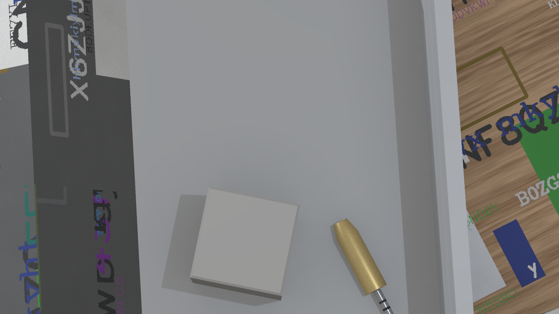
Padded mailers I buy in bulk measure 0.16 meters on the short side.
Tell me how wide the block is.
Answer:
0.04 meters
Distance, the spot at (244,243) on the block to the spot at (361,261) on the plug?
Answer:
0.059 meters
